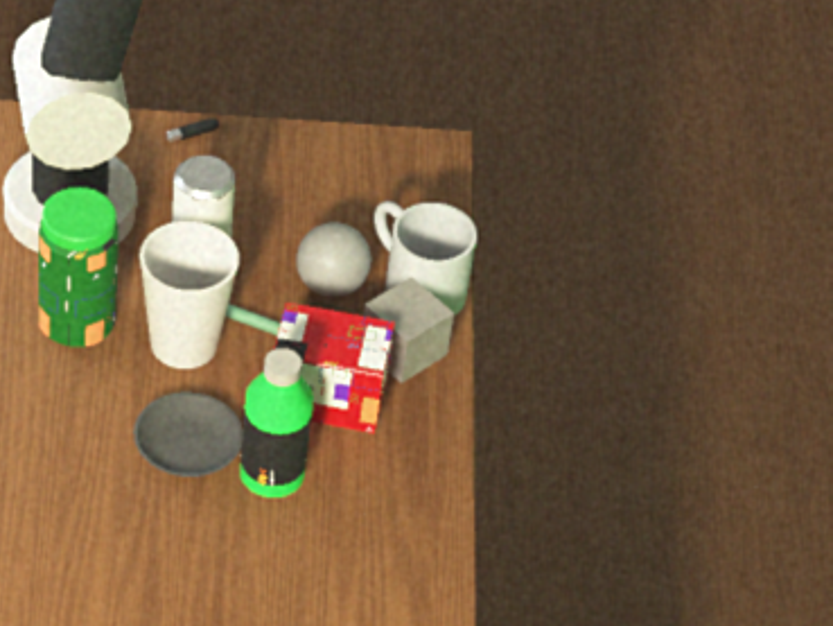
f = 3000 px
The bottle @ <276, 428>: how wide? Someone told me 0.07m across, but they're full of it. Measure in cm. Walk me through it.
Depth ≈ 250.3 cm
Endpoints: (243, 419), (311, 426)
Apparent size = √((311 - 243)² + (426 - 419)²) = 68 px
True size = depth · apparent size / focal length = 250.3 · 68 / 3000 = 5.7 cm
